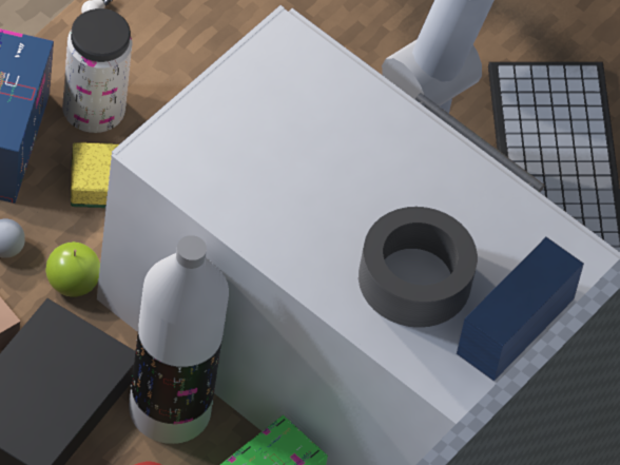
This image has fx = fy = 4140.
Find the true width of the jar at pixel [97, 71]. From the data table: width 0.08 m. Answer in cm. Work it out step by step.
Real size ~ 8.0 cm (given)
No estimate is needed, so the answer is 8.0 cm.
